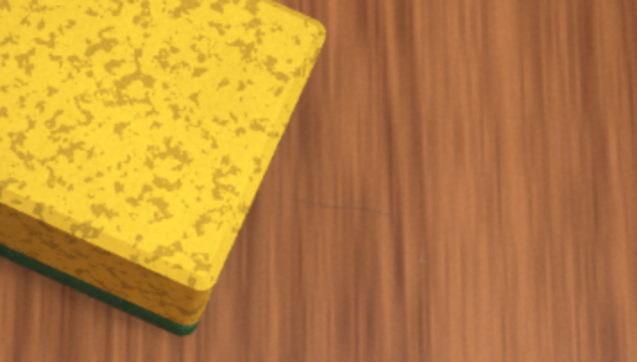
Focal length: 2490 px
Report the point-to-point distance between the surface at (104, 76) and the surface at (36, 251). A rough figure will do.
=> 3 centimetres.
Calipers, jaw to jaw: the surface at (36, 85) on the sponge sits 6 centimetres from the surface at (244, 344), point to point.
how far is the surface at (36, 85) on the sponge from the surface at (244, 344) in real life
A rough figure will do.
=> 6 centimetres.
